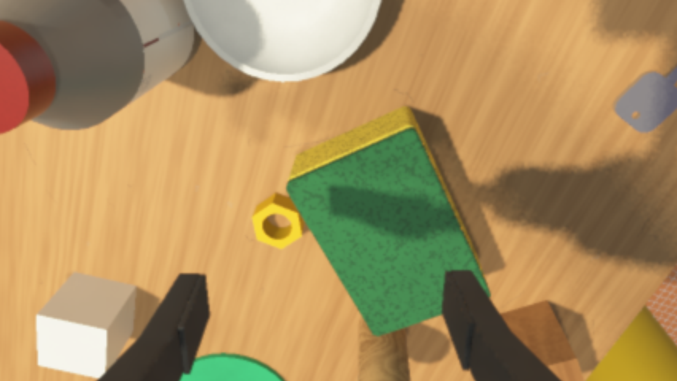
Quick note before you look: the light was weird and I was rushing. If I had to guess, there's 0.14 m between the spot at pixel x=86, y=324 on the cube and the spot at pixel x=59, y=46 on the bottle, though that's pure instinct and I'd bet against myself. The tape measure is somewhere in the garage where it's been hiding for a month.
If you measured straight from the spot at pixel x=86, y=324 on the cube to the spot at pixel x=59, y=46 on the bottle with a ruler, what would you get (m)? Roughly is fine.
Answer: Straight line: 0.19 m.
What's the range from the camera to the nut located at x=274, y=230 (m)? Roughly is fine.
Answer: 0.28 m from the camera.
